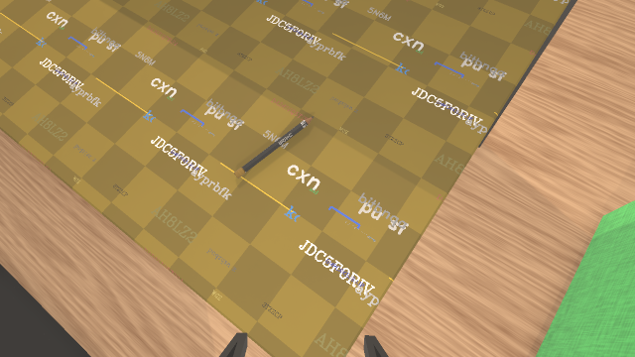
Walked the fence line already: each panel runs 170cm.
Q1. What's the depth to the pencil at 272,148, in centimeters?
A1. 37.2cm

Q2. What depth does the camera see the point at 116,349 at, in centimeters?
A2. 93.4cm

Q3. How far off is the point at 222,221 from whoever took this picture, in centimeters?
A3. 35.4cm

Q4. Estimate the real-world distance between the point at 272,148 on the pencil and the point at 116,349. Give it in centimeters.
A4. 84.8cm

